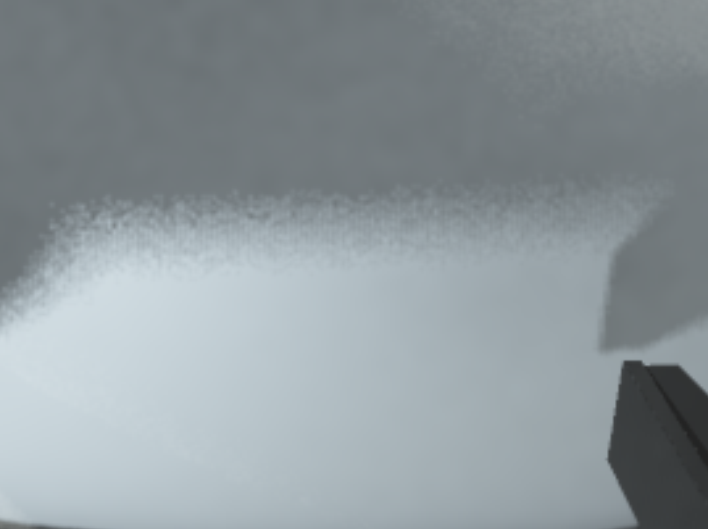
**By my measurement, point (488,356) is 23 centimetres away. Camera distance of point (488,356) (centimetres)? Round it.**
23 centimetres.

